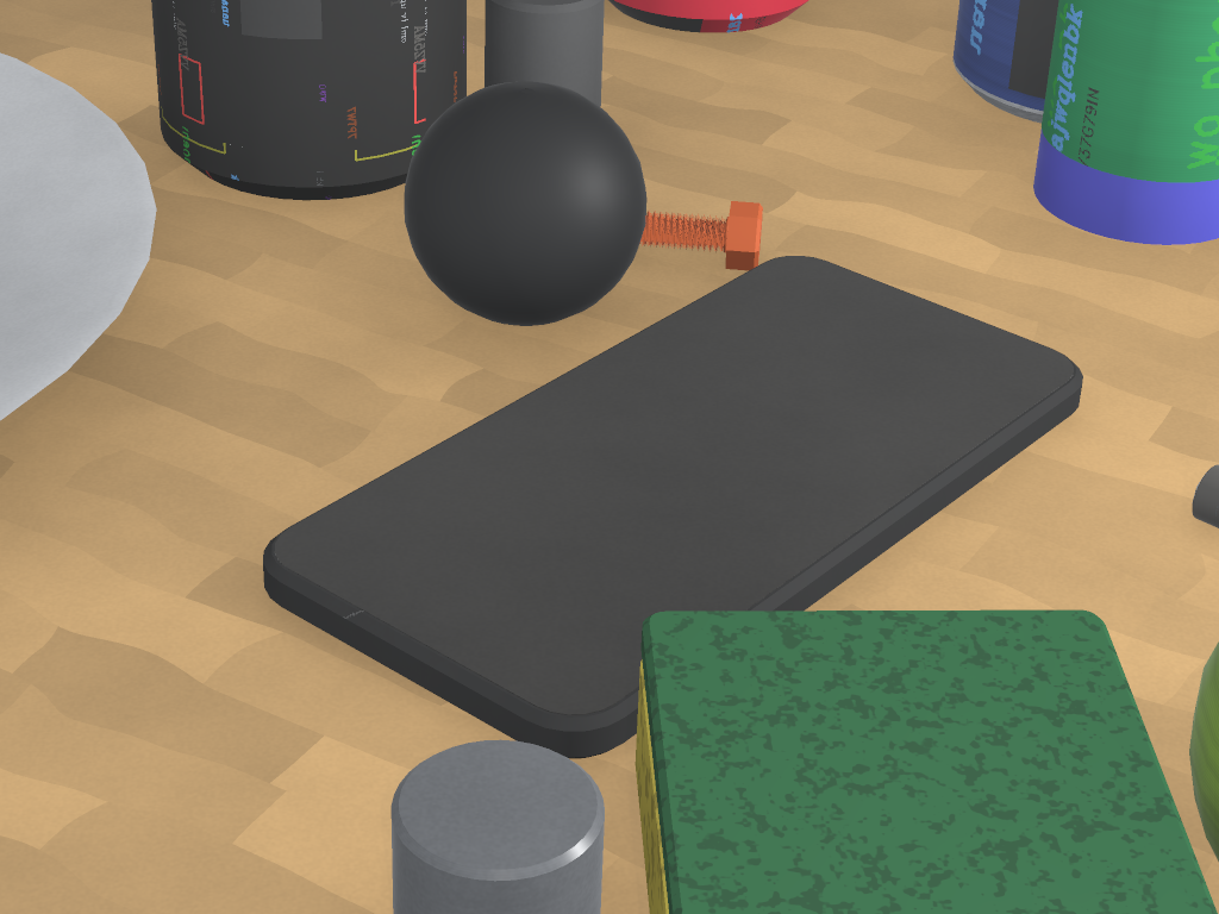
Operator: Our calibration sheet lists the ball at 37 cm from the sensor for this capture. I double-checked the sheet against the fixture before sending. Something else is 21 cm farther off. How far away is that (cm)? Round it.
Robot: It works out to 58 cm.
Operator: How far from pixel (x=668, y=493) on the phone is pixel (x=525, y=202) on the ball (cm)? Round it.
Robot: It comes to 6 cm.
